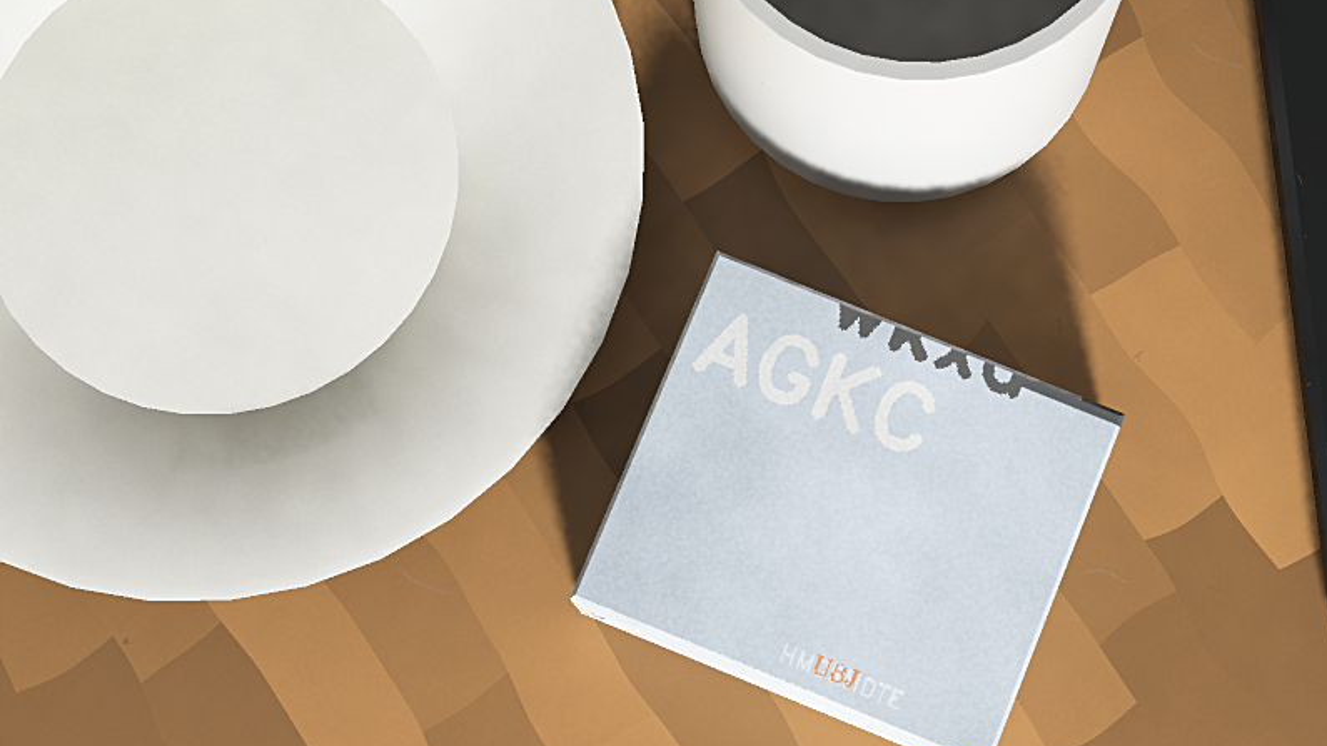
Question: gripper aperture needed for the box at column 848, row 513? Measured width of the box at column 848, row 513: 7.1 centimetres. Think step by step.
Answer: Real span = 7.1 cm (from the question)
So the width is 7.1 cm.
